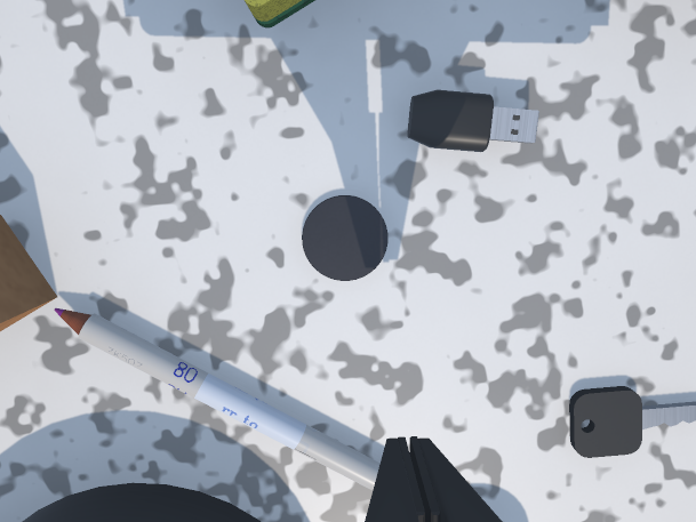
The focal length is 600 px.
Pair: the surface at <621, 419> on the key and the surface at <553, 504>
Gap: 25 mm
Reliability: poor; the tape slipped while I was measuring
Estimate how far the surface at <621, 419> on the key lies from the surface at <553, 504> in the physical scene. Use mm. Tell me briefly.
Roughly 33 mm.

